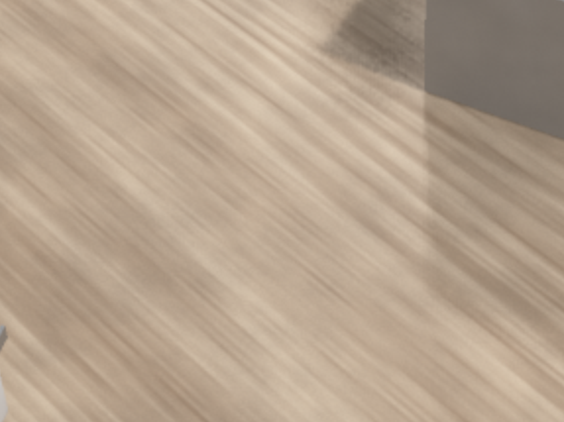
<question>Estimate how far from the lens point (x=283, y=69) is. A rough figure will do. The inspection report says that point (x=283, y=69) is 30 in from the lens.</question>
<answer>Depth: 30 in.</answer>
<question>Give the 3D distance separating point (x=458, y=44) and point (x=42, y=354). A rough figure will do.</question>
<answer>Straight line: 8 in.</answer>
